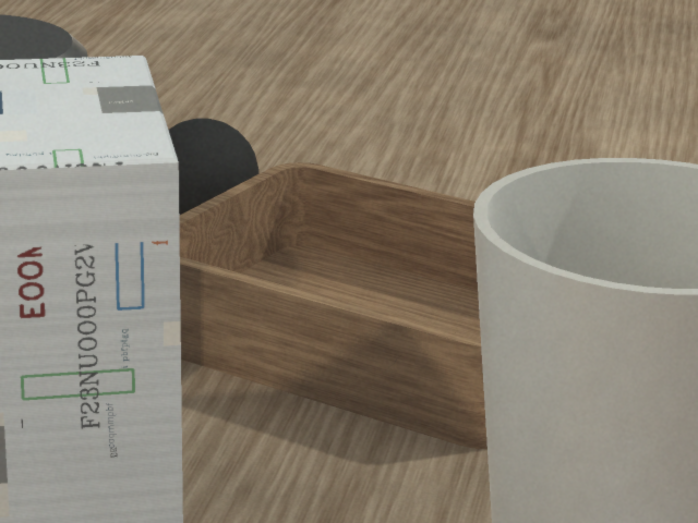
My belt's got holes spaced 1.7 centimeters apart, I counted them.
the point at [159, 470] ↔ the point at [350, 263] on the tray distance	30 centimeters
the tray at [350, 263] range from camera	66.6 centimeters
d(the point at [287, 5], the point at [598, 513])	62.6 centimeters
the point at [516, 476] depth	41.9 centimeters
